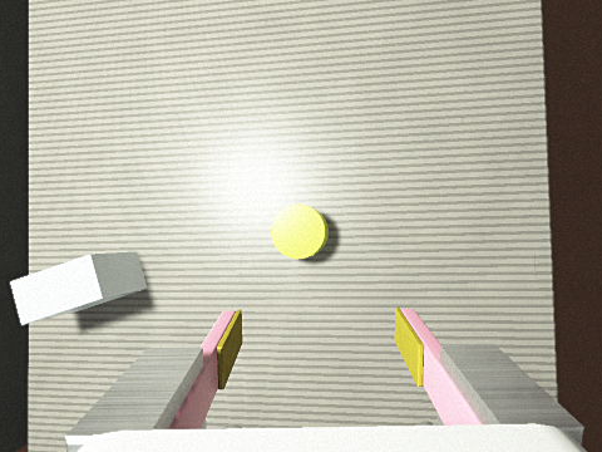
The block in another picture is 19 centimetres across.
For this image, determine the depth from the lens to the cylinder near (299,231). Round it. 42 centimetres.
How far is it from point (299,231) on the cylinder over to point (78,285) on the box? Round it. 23 centimetres.
